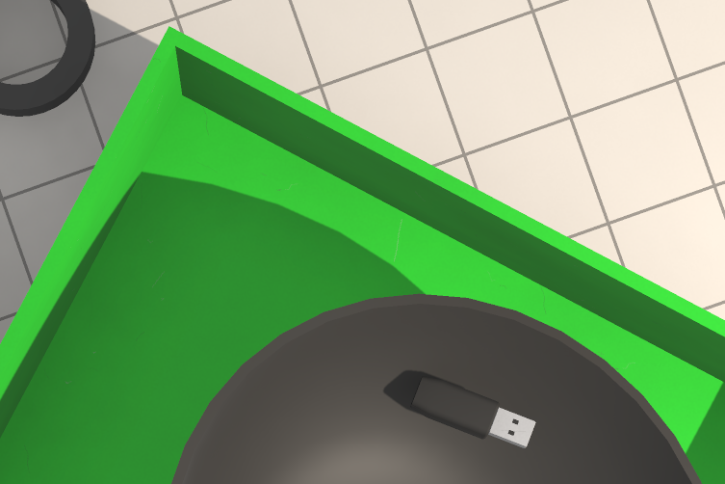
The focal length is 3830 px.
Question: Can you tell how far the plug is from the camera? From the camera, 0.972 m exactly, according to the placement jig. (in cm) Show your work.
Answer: Depth: about 97.2 cm (given)
Answer: 97.2 cm
